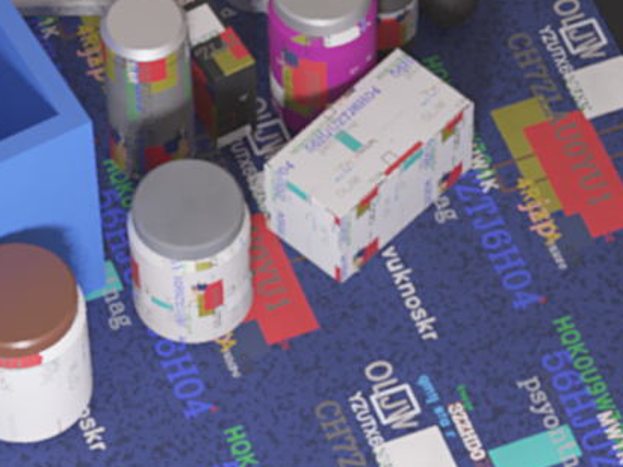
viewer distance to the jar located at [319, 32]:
2.77 metres
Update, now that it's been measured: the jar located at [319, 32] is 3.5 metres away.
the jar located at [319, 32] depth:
3.5 metres
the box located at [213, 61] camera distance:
3.55 metres
